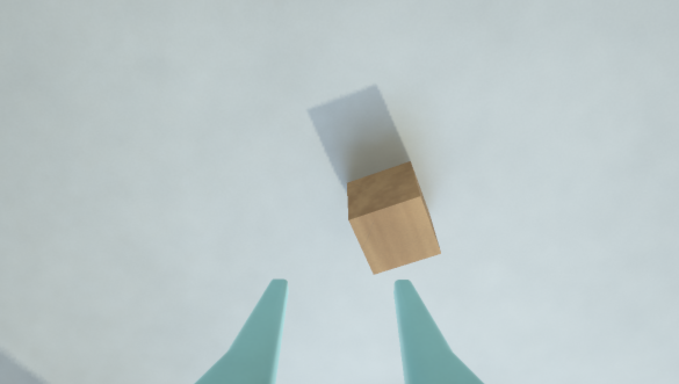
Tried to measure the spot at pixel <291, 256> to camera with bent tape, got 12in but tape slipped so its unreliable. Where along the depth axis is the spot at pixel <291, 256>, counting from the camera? About 9in.
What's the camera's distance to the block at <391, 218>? About 7in.
